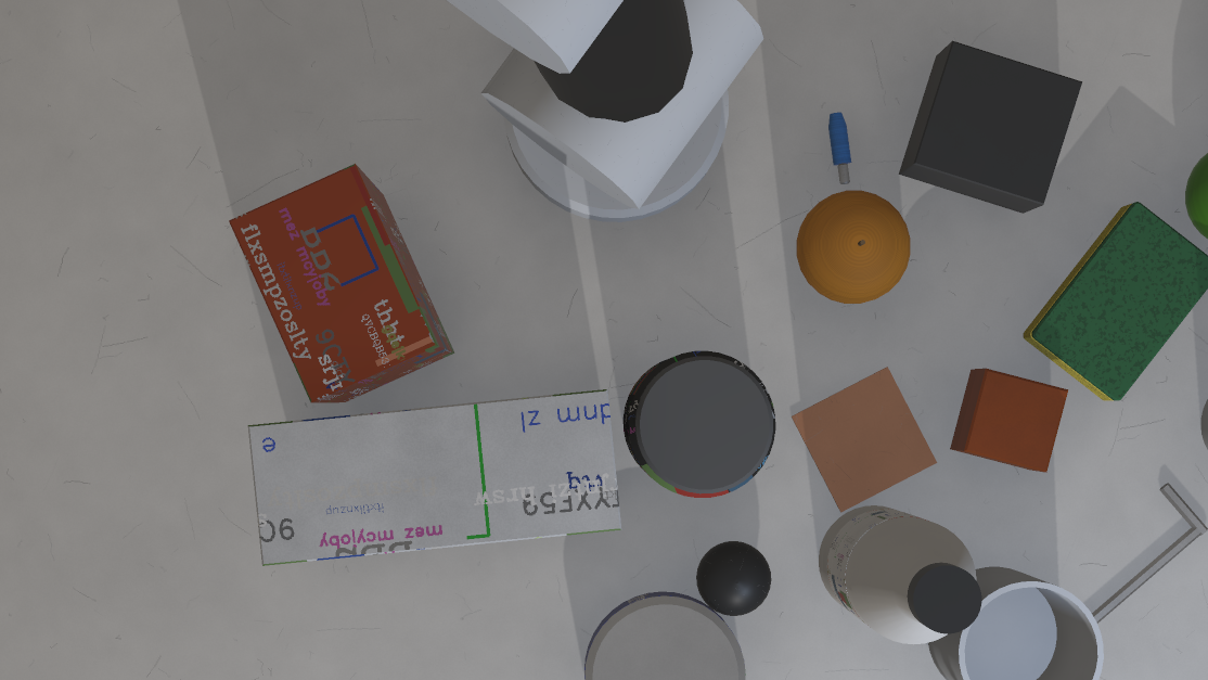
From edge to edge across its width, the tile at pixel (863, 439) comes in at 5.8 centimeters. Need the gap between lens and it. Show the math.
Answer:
Physical size = 5.8 cm (given)
Edge pixels: (815, 464), (912, 414)
Size in the image = sqrt((912 - 815)**2 + (464 - 414)**2) = 109 px
Focal length ~ 2200 px
Depth = focal length * physical size / size in the image = 2200 * 5.8 / 109 = 117.1 cm
